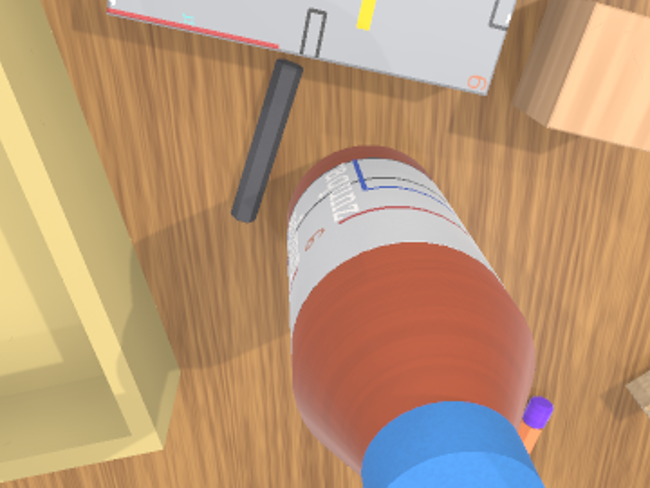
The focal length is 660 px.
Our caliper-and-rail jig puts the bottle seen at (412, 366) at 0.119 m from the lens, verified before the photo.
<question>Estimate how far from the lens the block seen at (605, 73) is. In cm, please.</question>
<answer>The depth is 18.2cm.</answer>
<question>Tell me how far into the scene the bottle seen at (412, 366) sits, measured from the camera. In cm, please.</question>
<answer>11.9cm from the camera.</answer>
